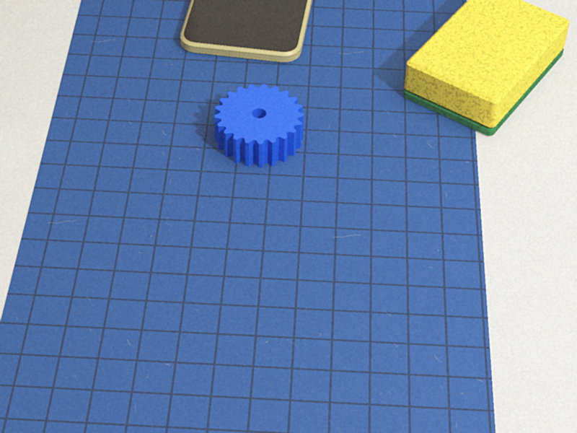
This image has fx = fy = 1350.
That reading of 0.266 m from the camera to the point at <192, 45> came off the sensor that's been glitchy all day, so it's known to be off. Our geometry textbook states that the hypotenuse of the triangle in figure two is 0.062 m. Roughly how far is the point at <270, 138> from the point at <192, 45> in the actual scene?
0.11 m
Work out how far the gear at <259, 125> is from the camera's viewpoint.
0.784 m
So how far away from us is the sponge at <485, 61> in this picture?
0.812 m
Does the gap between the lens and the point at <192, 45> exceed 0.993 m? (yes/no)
no
